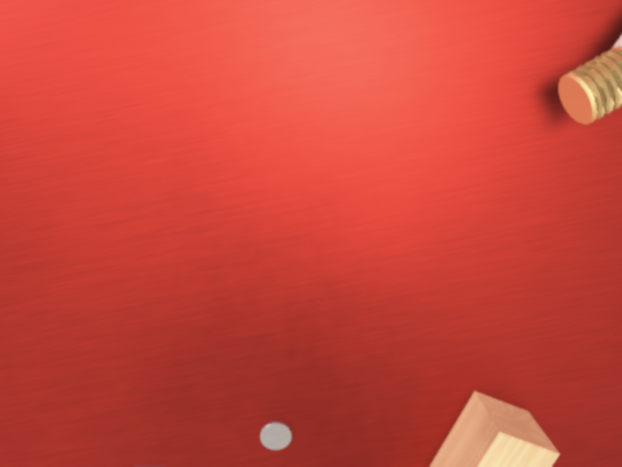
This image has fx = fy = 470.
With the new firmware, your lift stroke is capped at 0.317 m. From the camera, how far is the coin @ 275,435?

0.289 m

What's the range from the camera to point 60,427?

0.285 m

